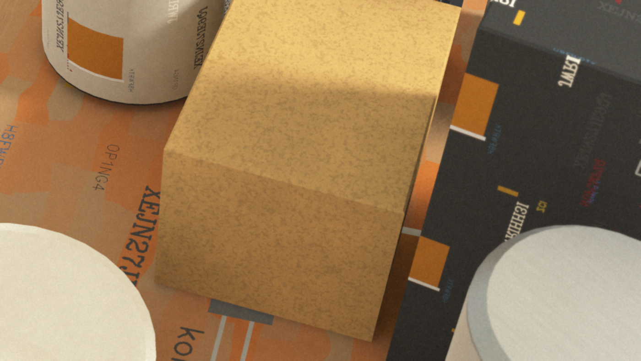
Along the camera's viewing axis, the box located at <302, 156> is 45 cm out.
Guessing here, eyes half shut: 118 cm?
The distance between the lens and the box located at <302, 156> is 45 cm.
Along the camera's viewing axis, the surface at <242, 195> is 46 cm out.
